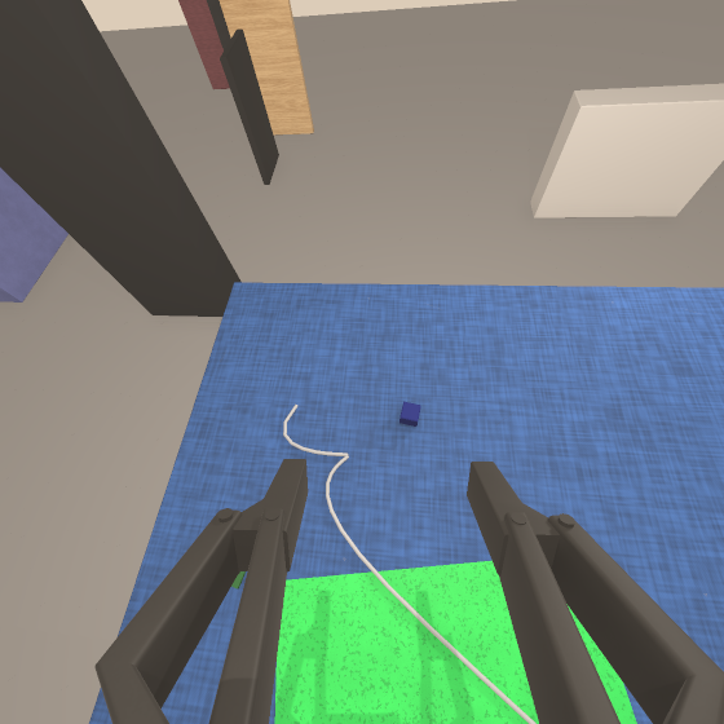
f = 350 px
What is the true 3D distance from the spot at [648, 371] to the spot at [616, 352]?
Approximately 0.042 meters

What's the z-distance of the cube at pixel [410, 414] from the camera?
Approximately 0.419 meters

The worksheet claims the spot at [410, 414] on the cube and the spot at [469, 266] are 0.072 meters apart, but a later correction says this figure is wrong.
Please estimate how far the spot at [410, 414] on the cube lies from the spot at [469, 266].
Approximately 1.486 meters

